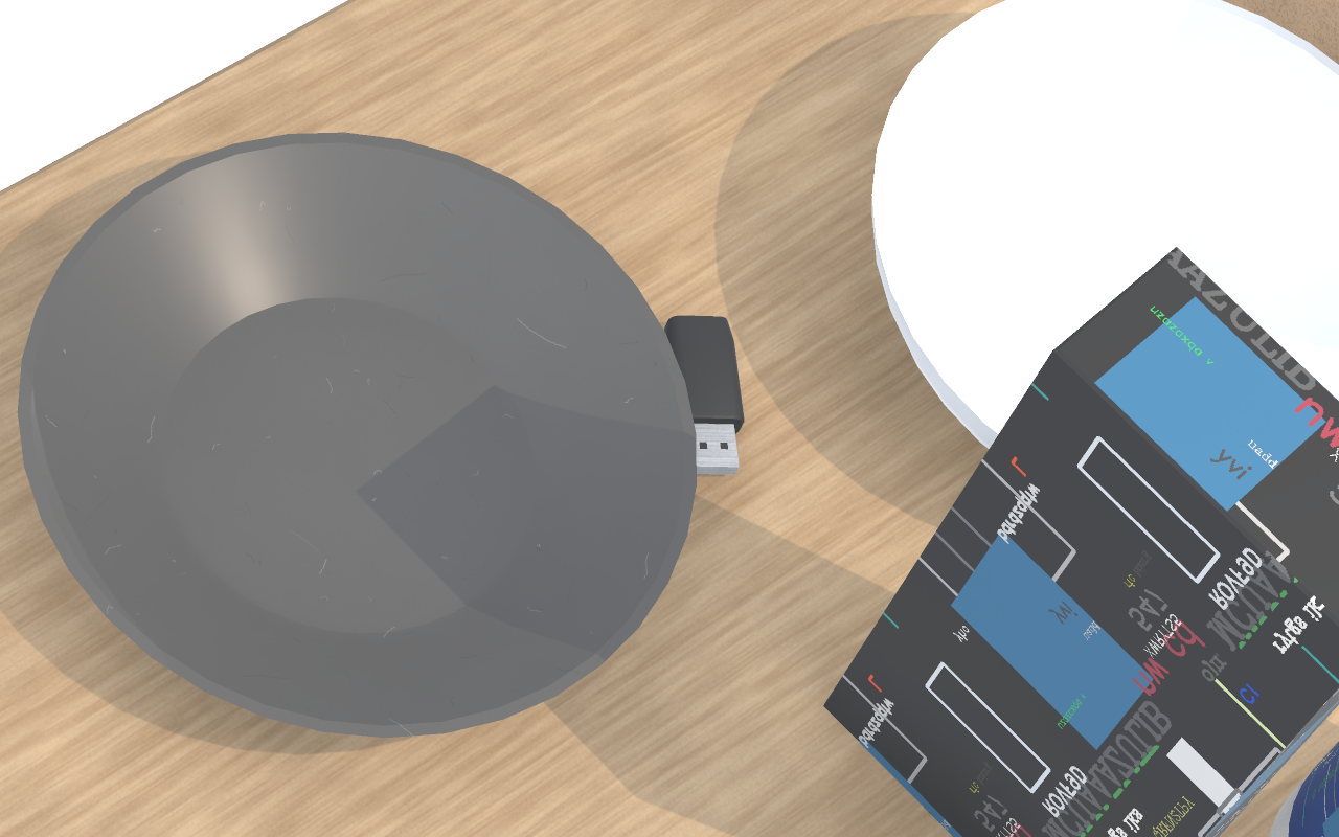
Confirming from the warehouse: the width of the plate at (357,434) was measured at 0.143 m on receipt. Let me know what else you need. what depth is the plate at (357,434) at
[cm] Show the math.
Physical span = 14.3 cm (as stated)
Edge pixels: (27, 344), (688, 525)
Span in pixels = √((688 − 27)² + (525 − 344)²) = 685 px
Focal length ≈ 4010 px
Distance = focal length × physical span ÷ span in pixels = 4010 × 14.3 ÷ 685 = 83.7 cm
